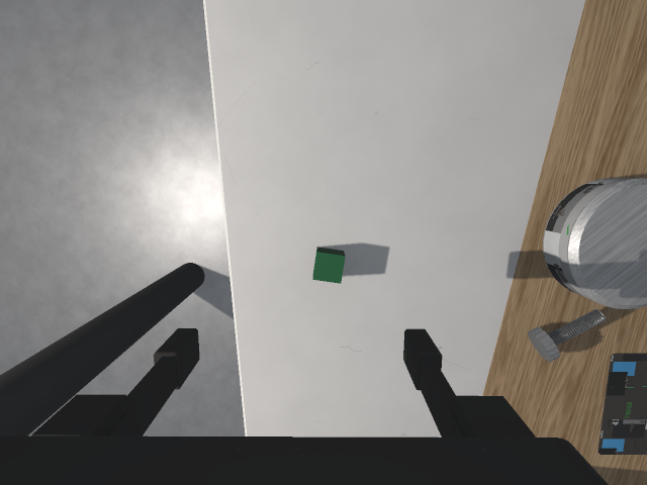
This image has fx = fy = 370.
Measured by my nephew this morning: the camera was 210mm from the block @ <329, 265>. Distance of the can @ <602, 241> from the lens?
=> 195mm
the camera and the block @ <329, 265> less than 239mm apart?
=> yes
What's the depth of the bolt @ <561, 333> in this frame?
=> 222mm
